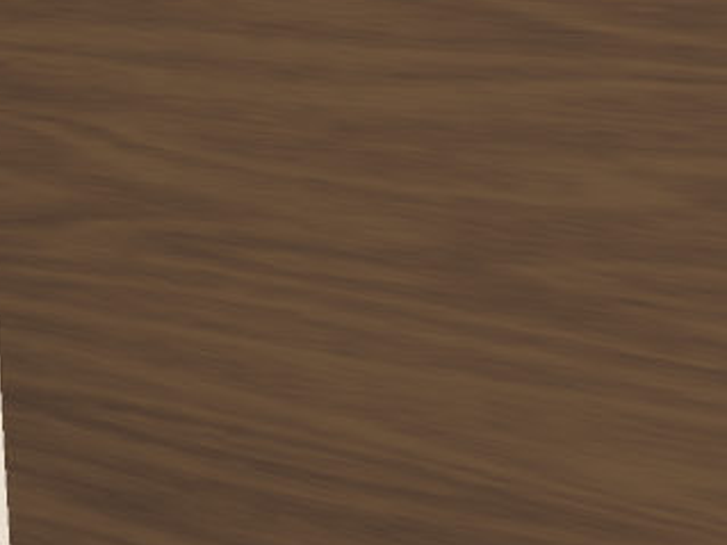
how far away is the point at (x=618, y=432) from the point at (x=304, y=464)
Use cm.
Approx. 15.6 cm
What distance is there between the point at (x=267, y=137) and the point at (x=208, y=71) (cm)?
Approx. 4 cm
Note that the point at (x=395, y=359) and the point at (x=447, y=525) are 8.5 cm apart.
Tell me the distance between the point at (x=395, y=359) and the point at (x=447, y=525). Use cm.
8.5 cm
